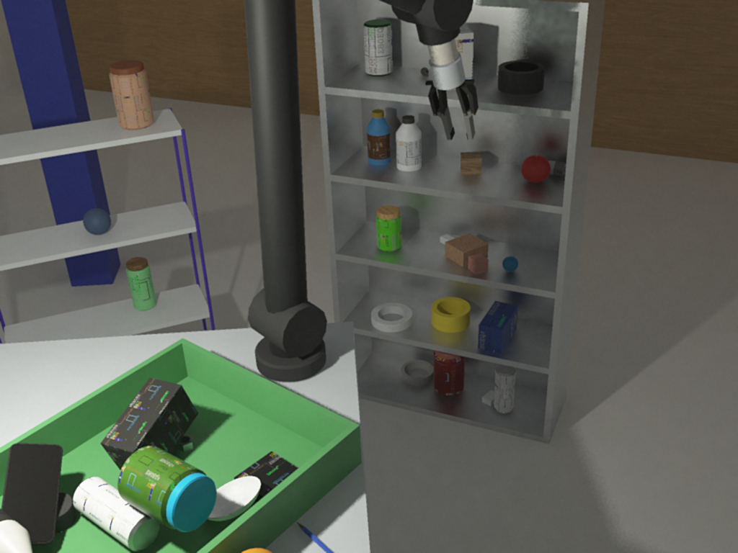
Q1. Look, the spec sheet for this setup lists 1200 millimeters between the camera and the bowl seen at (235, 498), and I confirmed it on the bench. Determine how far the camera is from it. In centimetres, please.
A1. 120 cm

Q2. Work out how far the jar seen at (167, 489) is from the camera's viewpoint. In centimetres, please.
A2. Approx. 107.2 cm

